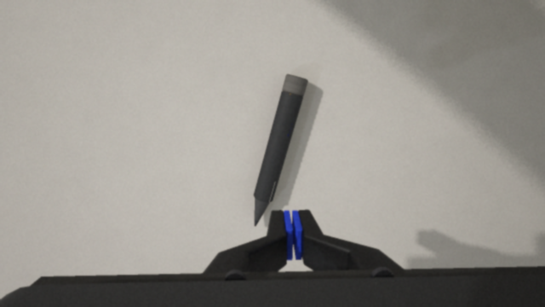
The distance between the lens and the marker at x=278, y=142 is 204 mm.
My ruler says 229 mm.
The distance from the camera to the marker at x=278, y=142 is 229 mm.
